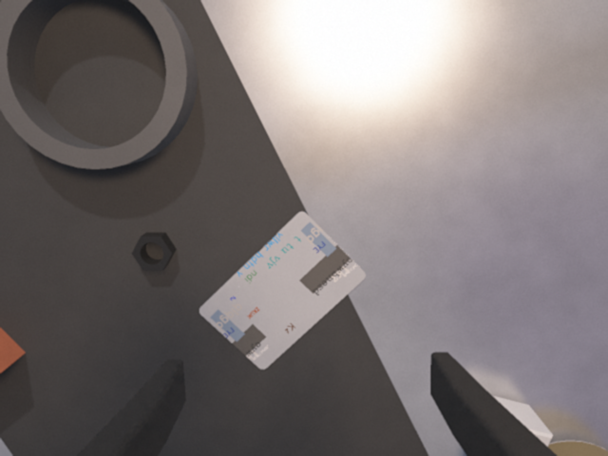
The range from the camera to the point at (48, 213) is 26.8 cm.
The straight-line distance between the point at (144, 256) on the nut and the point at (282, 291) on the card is 8 cm.
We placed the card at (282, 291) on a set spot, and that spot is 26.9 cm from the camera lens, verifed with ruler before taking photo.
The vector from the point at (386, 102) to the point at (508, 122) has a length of 6.5 cm.
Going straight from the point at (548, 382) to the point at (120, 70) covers 29.6 cm.
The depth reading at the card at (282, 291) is 26.9 cm.
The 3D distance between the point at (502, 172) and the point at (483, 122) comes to 2.9 cm.
